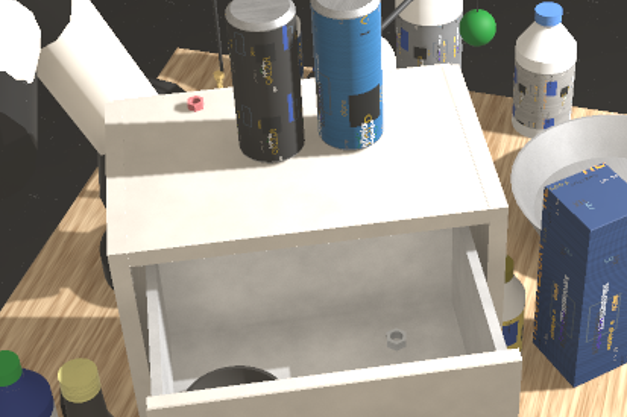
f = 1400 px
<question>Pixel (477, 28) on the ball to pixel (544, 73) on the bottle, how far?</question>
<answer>About 0.4 feet.</answer>
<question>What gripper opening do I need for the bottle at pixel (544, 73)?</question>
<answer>Roughly 0.2 feet.</answer>
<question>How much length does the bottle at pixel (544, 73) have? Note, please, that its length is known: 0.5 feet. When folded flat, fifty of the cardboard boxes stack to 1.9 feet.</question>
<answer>No need to estimate: it's 0.5 feet.</answer>
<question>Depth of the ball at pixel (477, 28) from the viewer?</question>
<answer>4.9 feet from the camera.</answer>
